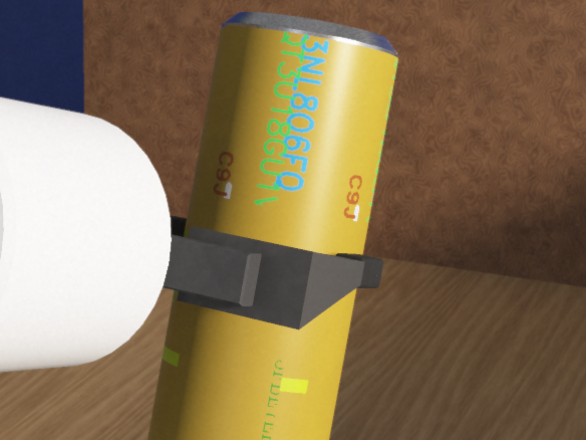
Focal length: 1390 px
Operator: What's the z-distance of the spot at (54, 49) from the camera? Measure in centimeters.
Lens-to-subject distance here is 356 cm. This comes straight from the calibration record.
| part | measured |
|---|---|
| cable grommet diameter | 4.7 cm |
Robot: 356 cm
